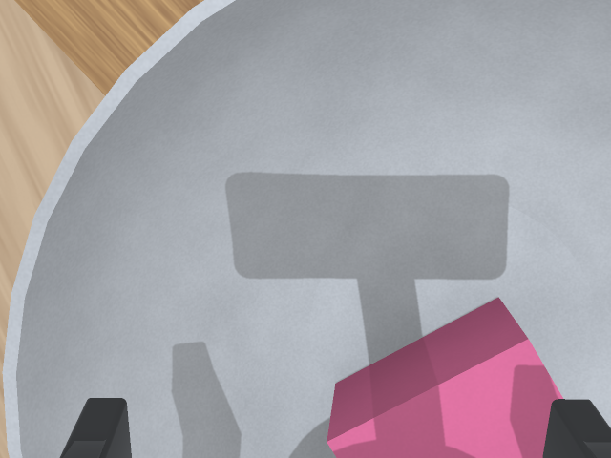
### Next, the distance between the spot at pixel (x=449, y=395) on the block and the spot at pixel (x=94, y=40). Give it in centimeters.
Around 13.9 centimeters.

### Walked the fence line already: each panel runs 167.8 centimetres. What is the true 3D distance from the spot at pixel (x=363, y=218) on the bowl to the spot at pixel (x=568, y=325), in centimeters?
That's roughly 6.5 centimeters.

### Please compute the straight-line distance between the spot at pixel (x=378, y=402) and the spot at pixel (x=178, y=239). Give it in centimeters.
I get 6.5 centimeters.

